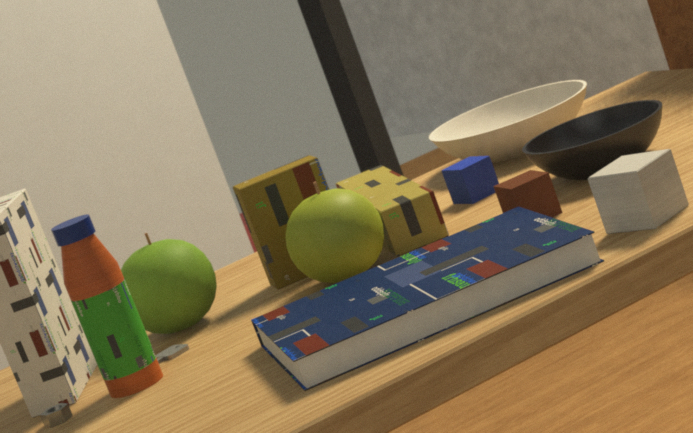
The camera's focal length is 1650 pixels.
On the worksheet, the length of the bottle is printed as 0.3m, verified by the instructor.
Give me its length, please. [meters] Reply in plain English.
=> The longest visible dimension of the bottle is 0.3m.
